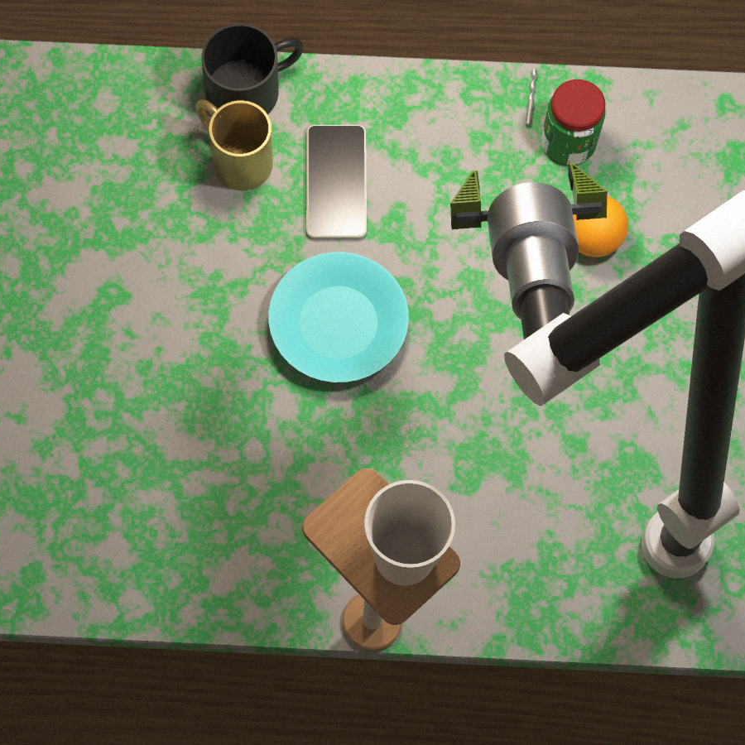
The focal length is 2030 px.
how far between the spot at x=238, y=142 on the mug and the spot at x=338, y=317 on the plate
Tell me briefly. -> I'd say 0.8 ft.
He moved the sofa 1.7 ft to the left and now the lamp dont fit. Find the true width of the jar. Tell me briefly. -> I'd estimate 0.2 ft.
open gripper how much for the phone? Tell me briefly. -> 0.2 ft, roughly.
